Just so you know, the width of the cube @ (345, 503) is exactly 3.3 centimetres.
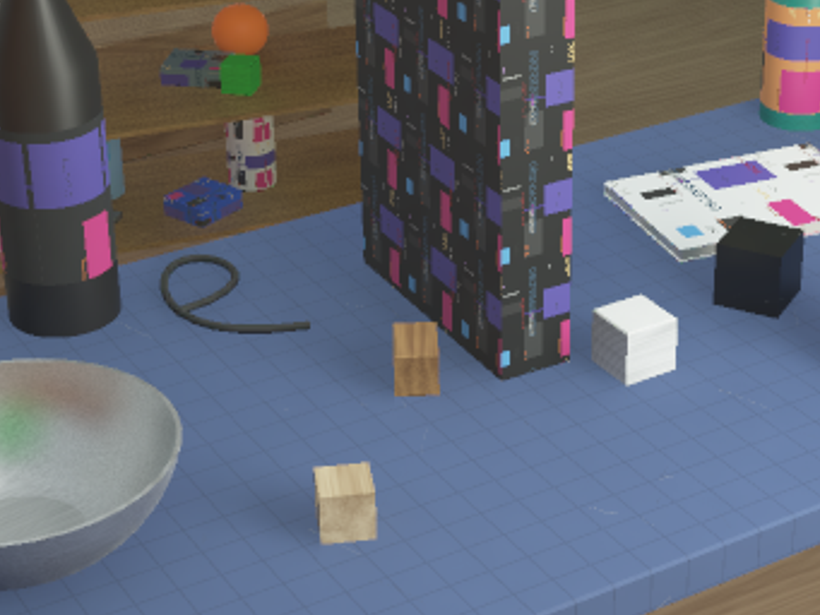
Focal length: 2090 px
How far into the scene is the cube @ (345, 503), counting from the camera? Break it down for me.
Real span = 3.3 cm (from the question)
Opposite edges: (315, 505), (373, 502)
Span in pixels = sqrt((373 - 315)**2 + (505 - 502)**2) = 58 px
Distance = focal length * real span / span in pixels = 2090 * 3.3 / 58 = 118.9 cm
